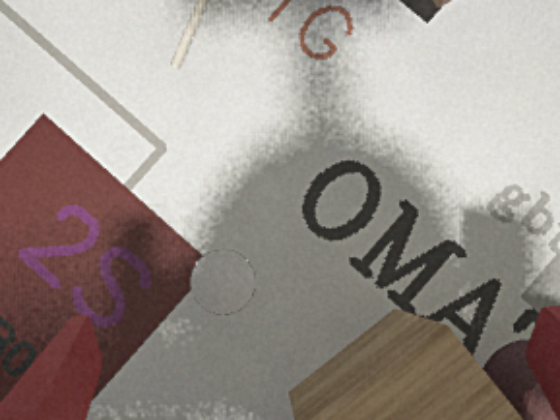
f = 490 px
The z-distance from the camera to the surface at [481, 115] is 16.3 centimeters.
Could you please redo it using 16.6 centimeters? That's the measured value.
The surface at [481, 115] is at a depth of 16.6 centimeters.
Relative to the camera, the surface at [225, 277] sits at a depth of 15.4 centimeters.
